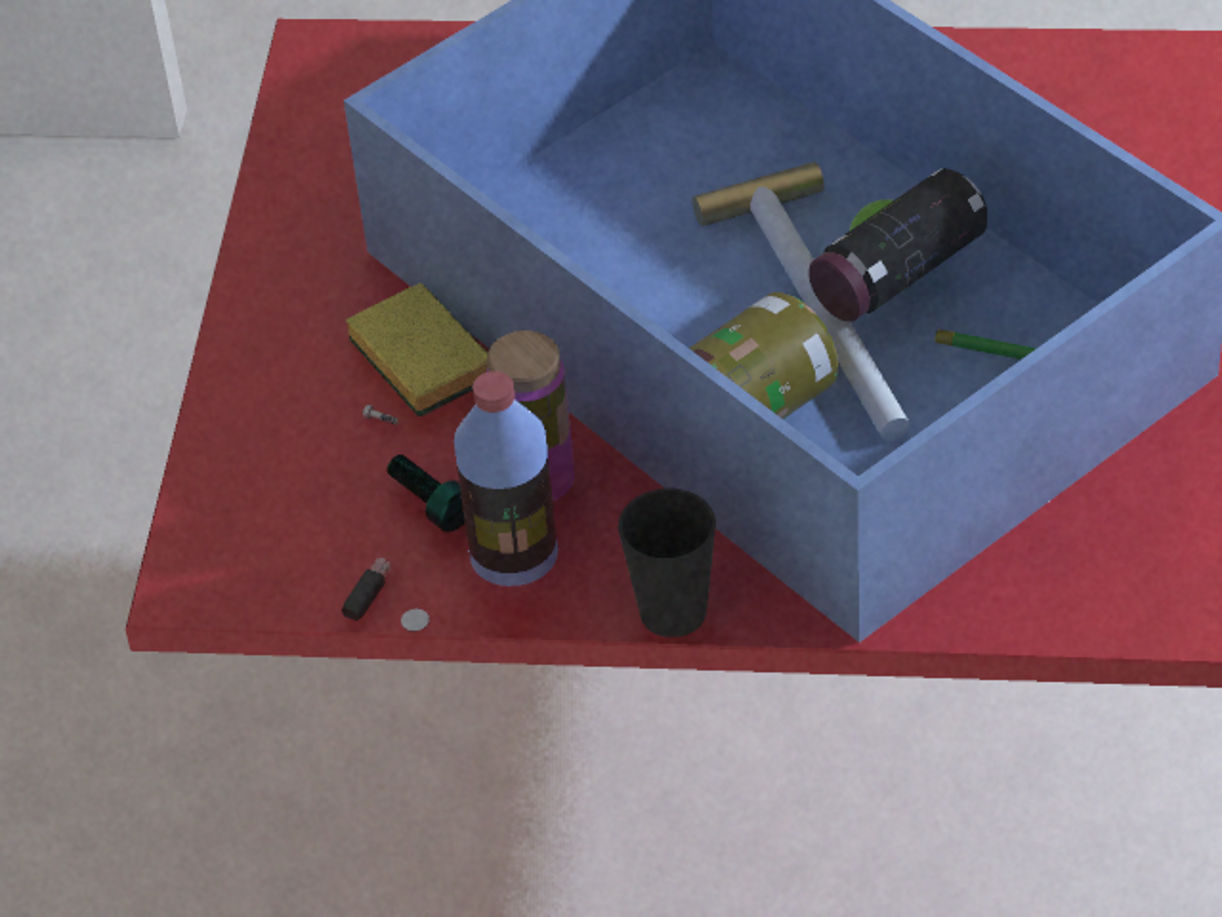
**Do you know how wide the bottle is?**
0.07 metres.

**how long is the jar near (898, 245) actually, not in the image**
0.16 metres.

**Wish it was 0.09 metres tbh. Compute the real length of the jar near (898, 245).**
0.16 metres.

